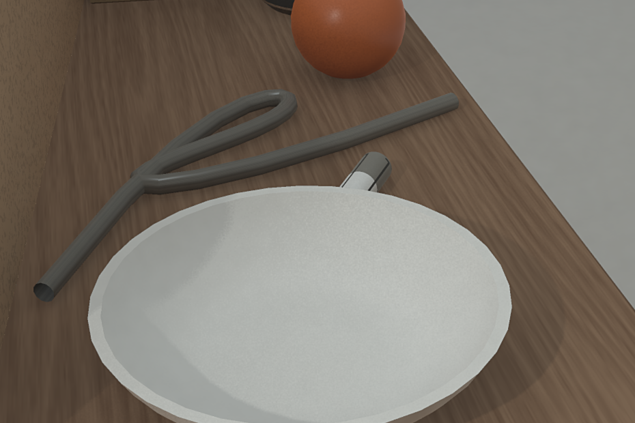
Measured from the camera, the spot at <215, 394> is 27 centimetres away.
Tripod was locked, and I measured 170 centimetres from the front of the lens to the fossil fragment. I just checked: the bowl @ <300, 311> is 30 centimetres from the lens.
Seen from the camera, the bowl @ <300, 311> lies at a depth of 30 centimetres.
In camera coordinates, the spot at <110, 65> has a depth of 45 centimetres.
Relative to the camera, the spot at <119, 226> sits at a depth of 35 centimetres.
